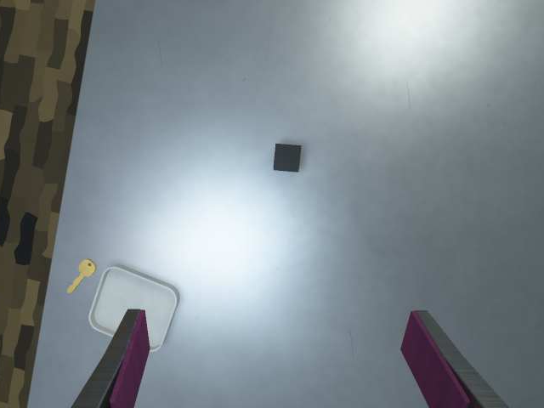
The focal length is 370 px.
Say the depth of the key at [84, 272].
42.8 cm
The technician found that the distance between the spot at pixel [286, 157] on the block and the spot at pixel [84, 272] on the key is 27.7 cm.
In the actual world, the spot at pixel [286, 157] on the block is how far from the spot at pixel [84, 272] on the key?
27.7 cm
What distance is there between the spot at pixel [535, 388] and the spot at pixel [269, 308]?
29.6 cm
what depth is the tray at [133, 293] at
42.8 cm
